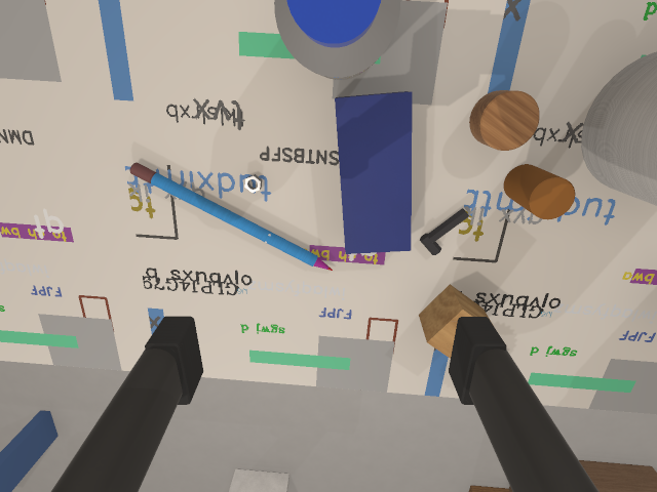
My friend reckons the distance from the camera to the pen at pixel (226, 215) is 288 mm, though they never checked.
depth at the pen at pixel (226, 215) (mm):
243
